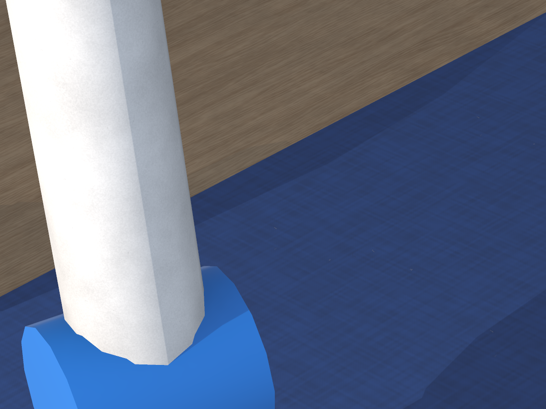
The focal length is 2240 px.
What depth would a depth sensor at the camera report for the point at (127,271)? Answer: 101.5 cm
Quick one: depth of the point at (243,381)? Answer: 105.4 cm
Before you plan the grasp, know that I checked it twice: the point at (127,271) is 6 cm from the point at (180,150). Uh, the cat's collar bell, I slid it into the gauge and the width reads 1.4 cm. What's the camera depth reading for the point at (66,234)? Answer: 101 cm
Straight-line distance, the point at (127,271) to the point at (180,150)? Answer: 6 cm
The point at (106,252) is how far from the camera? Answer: 100.5 cm
